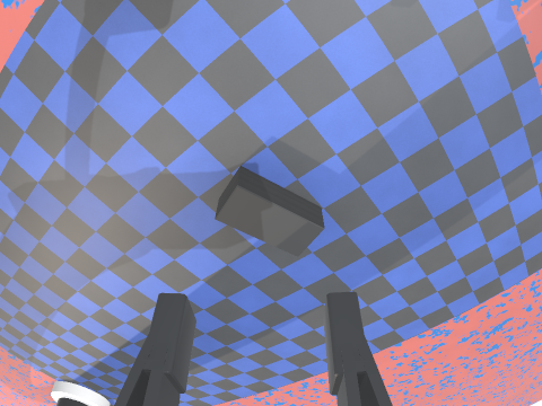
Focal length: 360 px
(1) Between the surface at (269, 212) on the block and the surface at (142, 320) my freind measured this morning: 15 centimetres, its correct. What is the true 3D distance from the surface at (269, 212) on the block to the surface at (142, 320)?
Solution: 15 centimetres.
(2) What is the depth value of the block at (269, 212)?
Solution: Approx. 15.6 centimetres.
